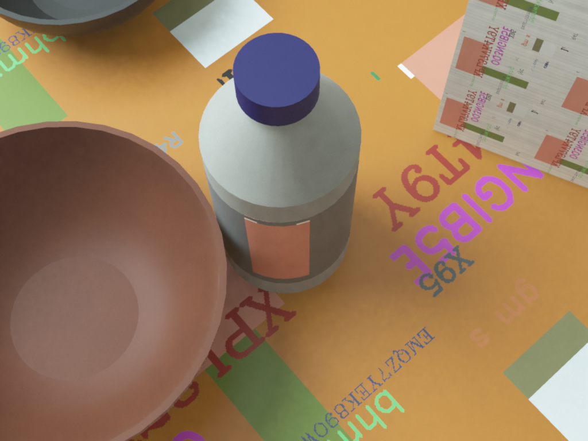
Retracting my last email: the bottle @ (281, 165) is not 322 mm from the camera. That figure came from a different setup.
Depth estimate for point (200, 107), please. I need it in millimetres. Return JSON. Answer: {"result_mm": 461}
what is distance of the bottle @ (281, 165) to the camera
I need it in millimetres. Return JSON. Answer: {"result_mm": 315}
